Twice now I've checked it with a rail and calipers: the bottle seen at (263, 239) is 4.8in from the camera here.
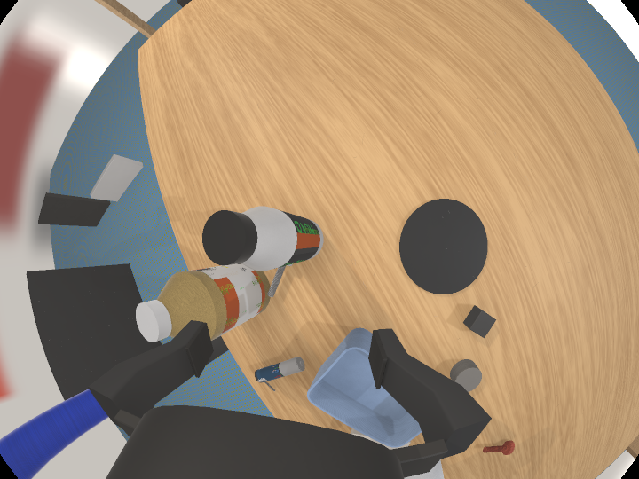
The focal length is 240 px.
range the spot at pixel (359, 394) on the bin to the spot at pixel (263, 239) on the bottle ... 7.9in
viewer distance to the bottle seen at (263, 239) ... 4.8in
